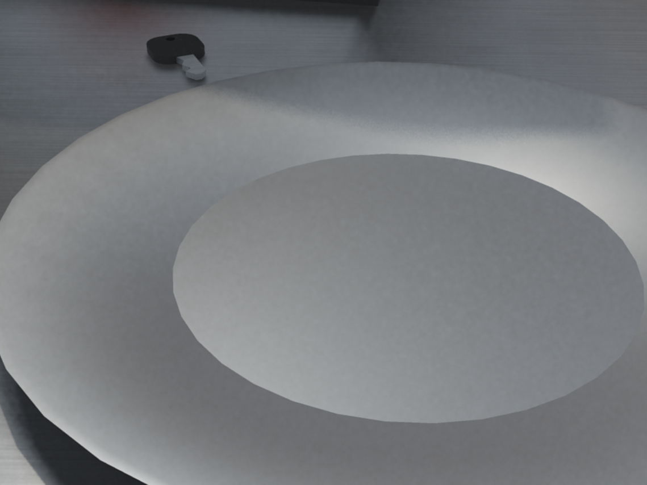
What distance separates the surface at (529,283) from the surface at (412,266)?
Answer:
Looks like 36 millimetres.
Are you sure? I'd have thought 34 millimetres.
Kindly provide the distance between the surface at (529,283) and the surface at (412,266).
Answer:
Approximately 36 millimetres.
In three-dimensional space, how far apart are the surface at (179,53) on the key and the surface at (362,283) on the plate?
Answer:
Roughly 184 millimetres.
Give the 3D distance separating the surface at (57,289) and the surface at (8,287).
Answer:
roughly 13 millimetres
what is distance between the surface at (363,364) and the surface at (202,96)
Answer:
That's roughly 151 millimetres.
